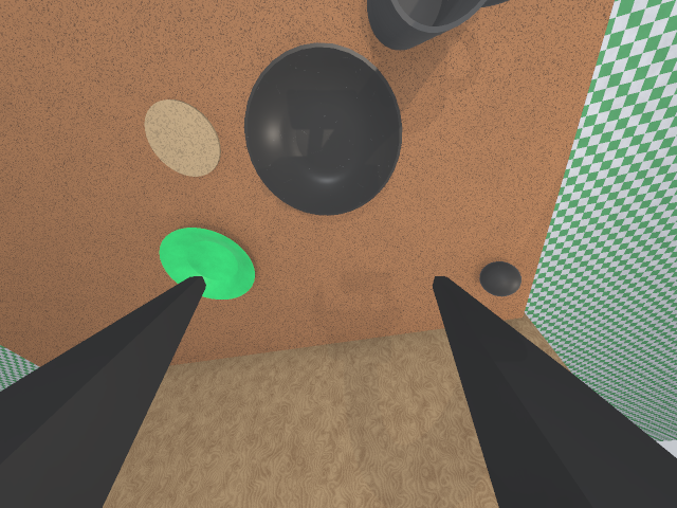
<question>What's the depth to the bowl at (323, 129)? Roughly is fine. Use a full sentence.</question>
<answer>The bowl at (323, 129) sits 11 inches from the camera.</answer>
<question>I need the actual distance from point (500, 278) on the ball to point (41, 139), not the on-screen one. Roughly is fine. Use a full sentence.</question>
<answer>The segment joining point (500, 278) on the ball and point (41, 139) has a length of 26 inches.</answer>
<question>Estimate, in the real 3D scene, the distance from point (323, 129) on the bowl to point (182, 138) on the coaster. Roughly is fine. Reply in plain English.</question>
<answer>Straight-line distance, point (323, 129) on the bowl to point (182, 138) on the coaster: 7 inches.</answer>
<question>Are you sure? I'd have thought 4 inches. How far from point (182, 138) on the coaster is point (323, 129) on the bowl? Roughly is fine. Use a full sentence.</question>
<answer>Taking depth into account, point (323, 129) on the bowl and point (182, 138) on the coaster are 7 inches apart.</answer>
